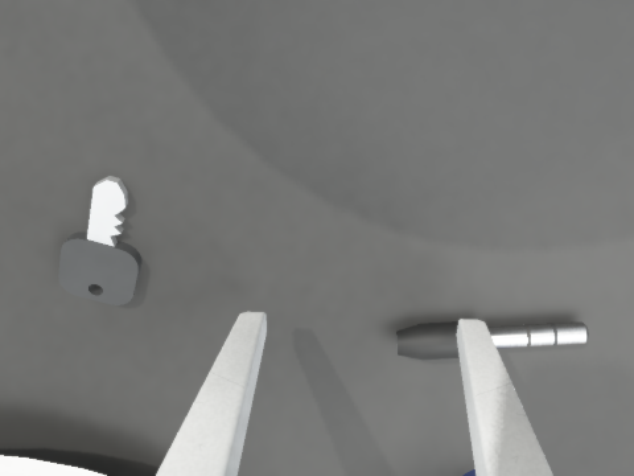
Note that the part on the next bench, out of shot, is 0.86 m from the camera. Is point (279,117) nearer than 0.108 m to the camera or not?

no

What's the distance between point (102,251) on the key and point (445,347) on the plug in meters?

As the crow flies, point (102,251) on the key to point (445,347) on the plug is 0.096 m.

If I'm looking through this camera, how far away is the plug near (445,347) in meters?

Measured from the camera, the plug near (445,347) is 0.163 m away.

